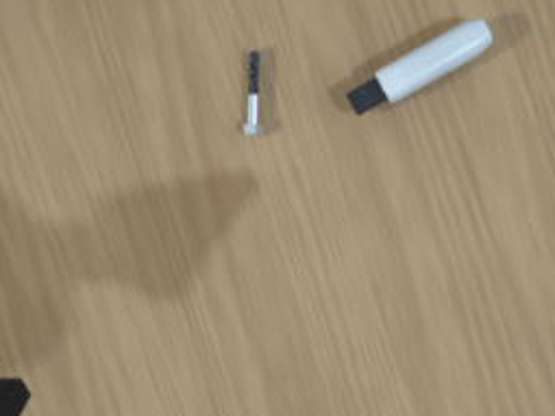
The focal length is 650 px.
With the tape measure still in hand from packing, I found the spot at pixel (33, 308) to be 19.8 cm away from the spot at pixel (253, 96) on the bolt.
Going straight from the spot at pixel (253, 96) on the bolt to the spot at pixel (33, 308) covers 19.8 cm.
